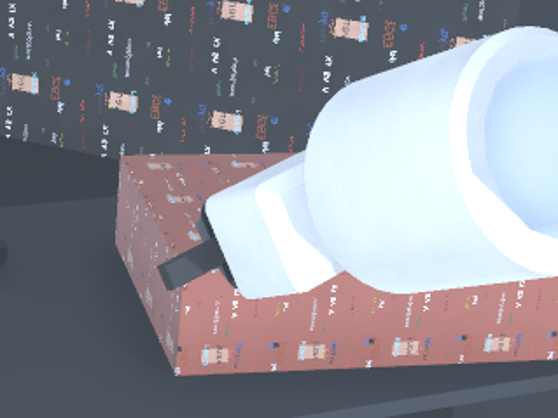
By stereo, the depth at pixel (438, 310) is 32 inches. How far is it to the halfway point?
16 inches.

